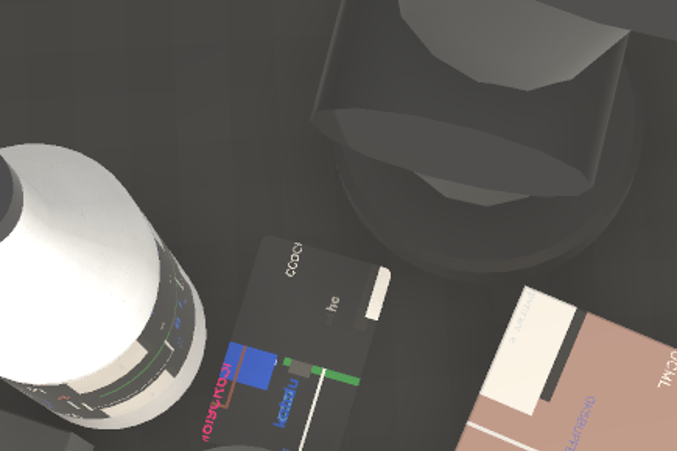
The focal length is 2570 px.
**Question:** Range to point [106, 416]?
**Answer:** 977mm.

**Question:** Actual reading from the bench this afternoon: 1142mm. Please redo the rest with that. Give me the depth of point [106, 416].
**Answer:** 1142mm.

